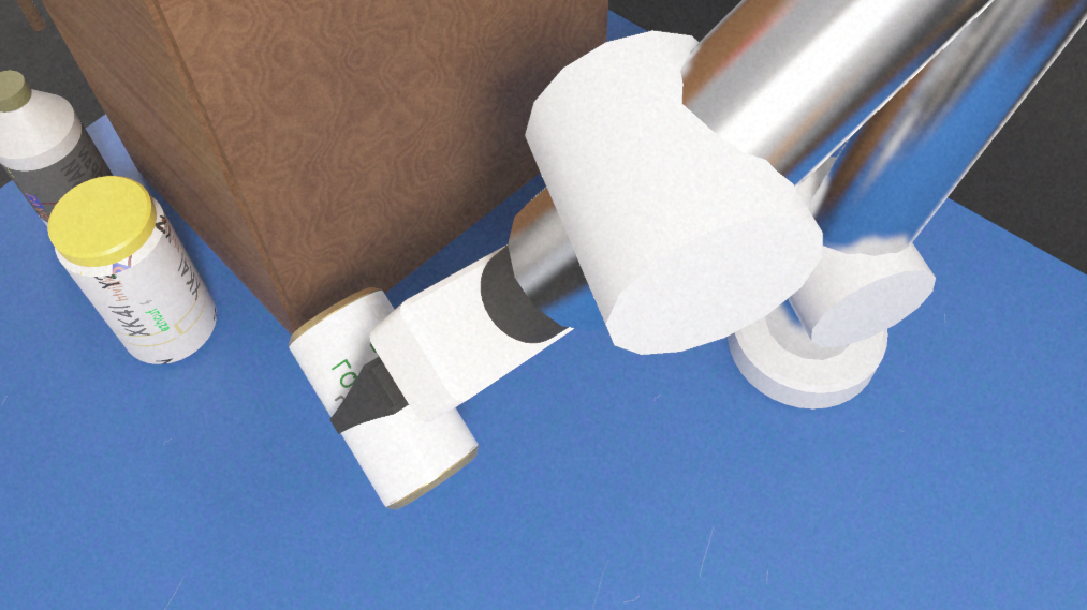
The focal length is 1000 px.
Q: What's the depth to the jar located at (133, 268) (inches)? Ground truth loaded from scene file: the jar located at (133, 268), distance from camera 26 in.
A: 26
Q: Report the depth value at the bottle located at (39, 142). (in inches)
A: 29.5
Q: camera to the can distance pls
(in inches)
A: 22.8
